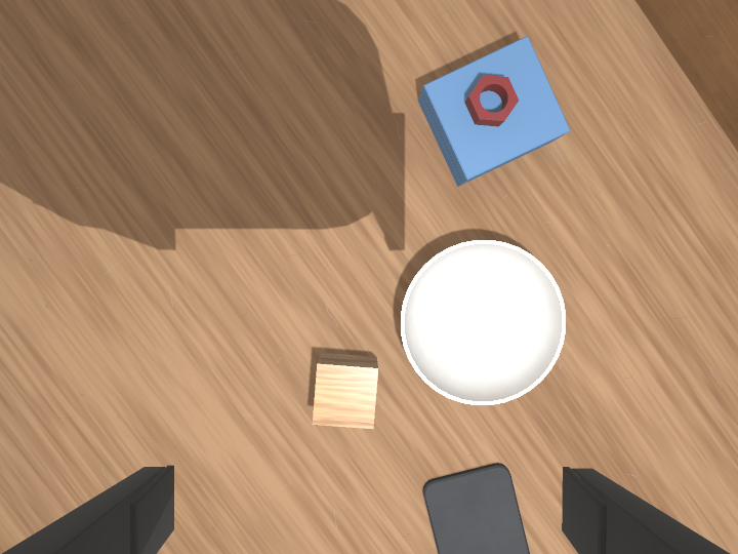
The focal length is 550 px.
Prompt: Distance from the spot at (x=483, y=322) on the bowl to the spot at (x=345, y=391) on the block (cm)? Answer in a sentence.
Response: In the real scene, the spot at (x=345, y=391) on the block and the spot at (x=483, y=322) on the bowl are separated by 13.2 centimetres, point to point.

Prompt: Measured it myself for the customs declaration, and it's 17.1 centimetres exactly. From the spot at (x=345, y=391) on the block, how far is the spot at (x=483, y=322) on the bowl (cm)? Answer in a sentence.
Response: The direct distance between the spot at (x=345, y=391) on the block and the spot at (x=483, y=322) on the bowl works out to 17.1 centimetres.

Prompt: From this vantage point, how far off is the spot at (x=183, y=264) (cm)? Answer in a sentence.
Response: The z-distance from the camera to the spot at (x=183, y=264) is 59.8 centimetres.

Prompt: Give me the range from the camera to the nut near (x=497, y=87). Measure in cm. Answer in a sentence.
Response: The camera is separated from the nut near (x=497, y=87) by 52.4 centimetres.

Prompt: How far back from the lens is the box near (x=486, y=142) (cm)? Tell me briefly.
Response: The depth of the box near (x=486, y=142) is 54 centimetres.

